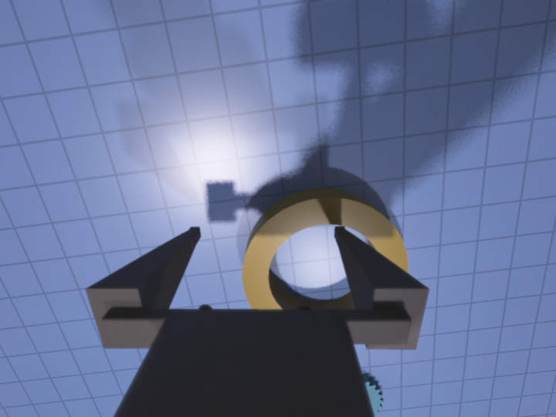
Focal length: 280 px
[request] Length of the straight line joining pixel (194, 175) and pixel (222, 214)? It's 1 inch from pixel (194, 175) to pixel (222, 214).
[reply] 1 inch.
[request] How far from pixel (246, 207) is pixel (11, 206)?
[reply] 4.9 inches.
